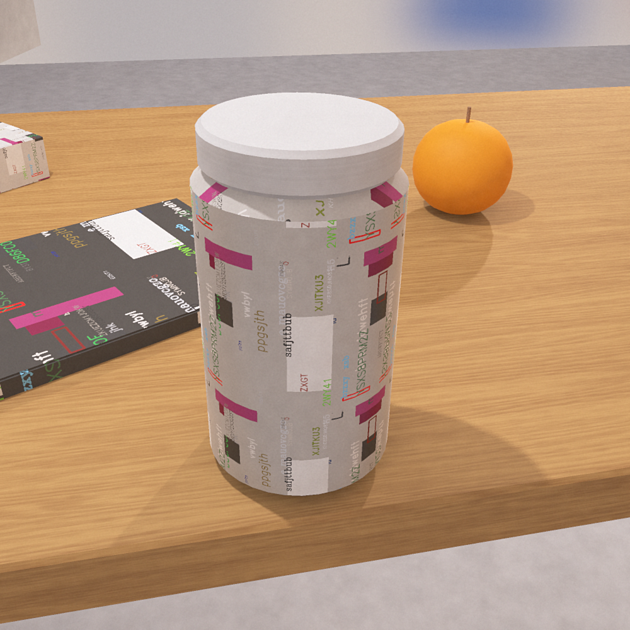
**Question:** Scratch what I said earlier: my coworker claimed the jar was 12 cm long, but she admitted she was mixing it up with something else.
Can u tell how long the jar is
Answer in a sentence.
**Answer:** The overall length of the jar works out to 15 cm.

